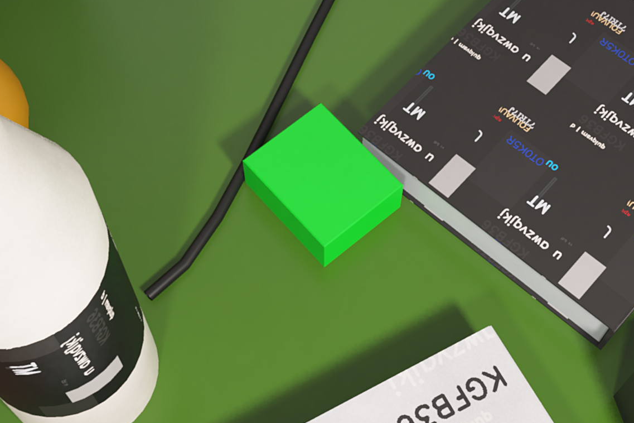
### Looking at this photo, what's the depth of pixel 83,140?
Approximately 480 millimeters.

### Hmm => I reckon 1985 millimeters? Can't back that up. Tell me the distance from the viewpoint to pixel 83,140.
Approximately 480 millimeters.

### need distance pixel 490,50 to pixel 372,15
Approximately 64 millimeters.

